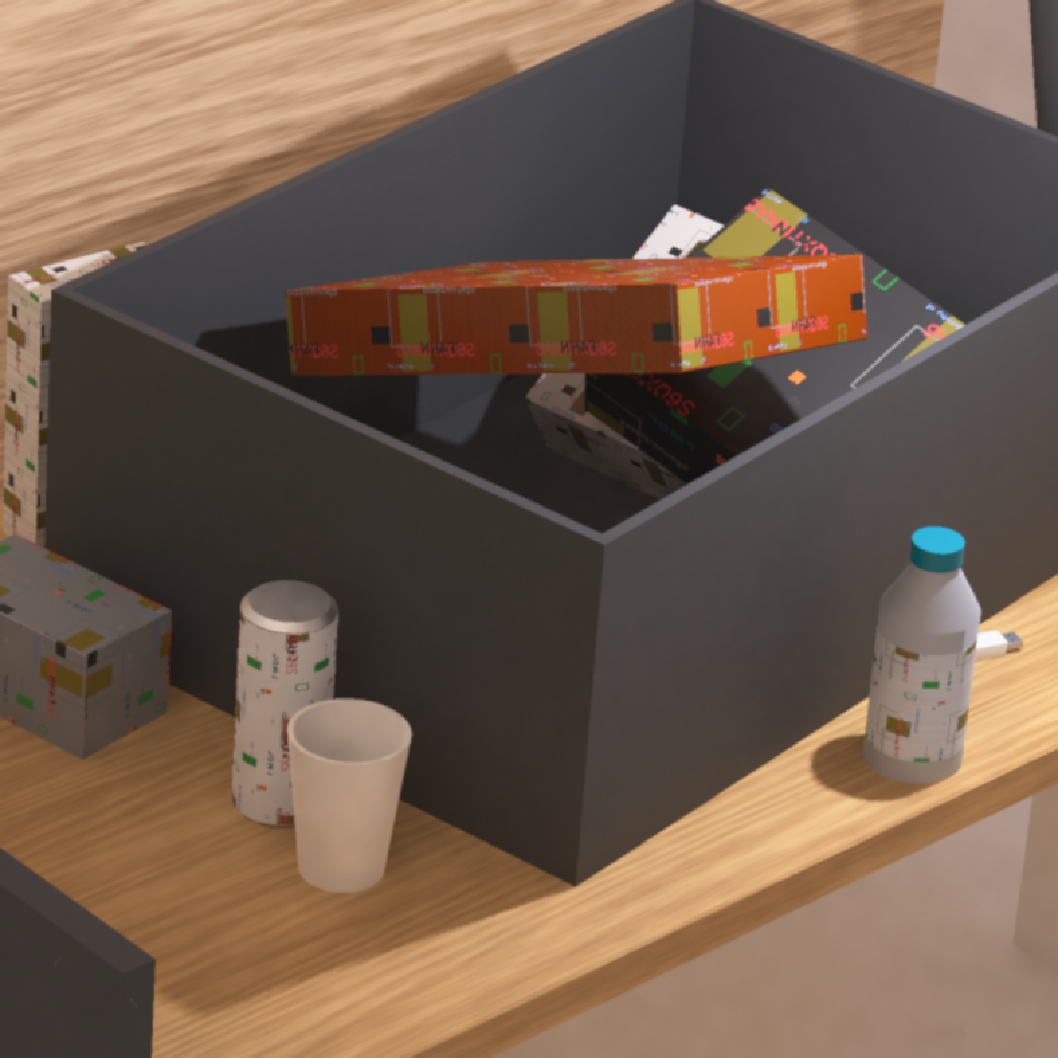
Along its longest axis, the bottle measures 0.15 metres.
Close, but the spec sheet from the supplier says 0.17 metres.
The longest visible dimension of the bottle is 0.17 metres.
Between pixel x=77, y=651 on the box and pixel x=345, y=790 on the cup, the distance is 0.22 metres.
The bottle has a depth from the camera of 3.41 metres.
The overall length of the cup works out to 0.12 metres.
